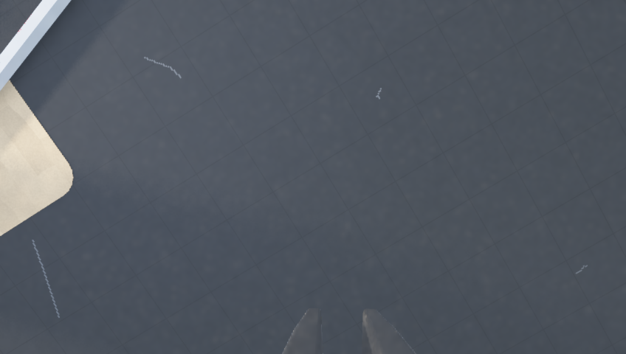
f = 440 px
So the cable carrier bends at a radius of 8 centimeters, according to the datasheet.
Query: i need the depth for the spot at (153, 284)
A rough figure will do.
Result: Approximately 18 centimeters.
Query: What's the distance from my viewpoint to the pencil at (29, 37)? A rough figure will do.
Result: Maybe 16 centimeters.
